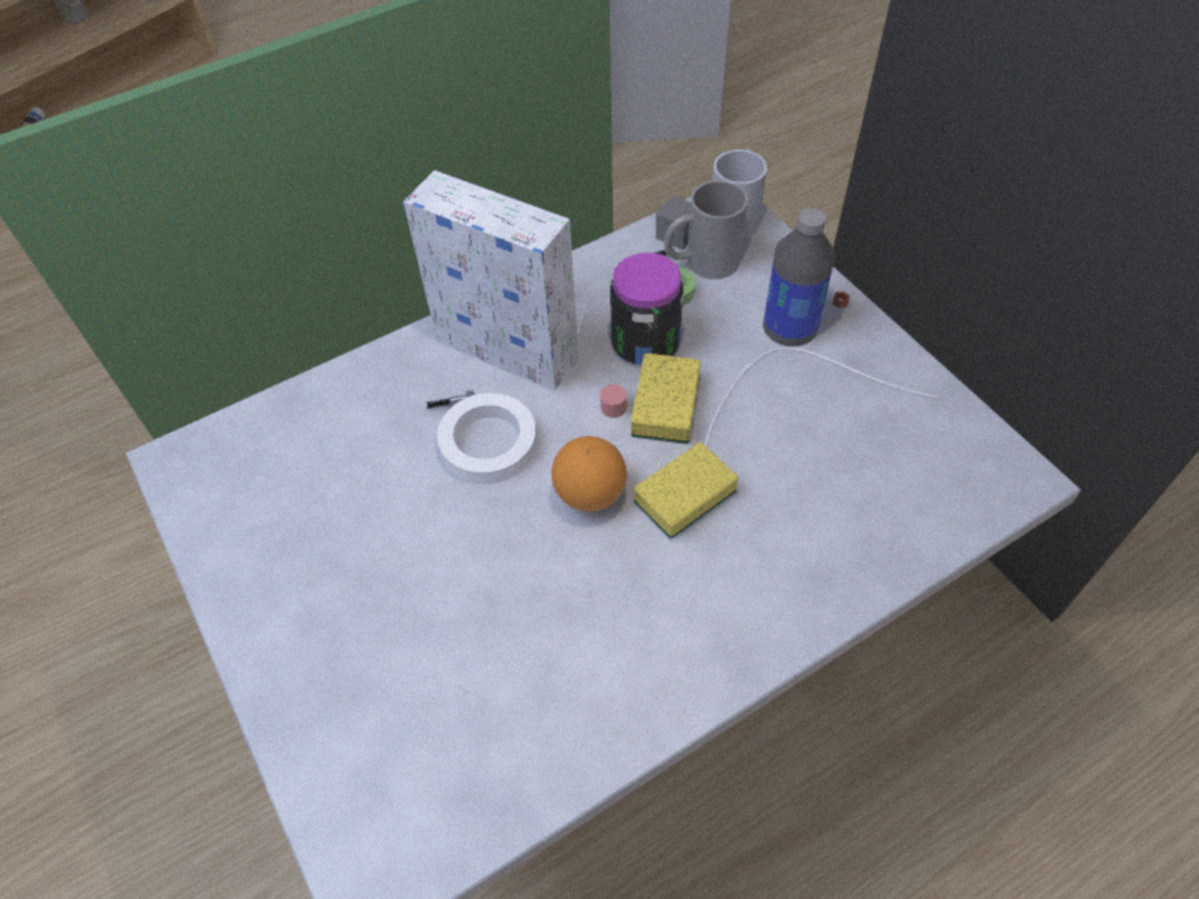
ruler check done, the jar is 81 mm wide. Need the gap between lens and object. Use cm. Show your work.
Actual size ~ 8.1 cm, as given
Edges: (610, 309), (681, 309)
Size in the image = 681 - 610 = 71 px
Focal length ~ 970 px
Distance from the camera = focal length * actual size / size in the image = 970 * 8.1 / 71 = 110.7 cm
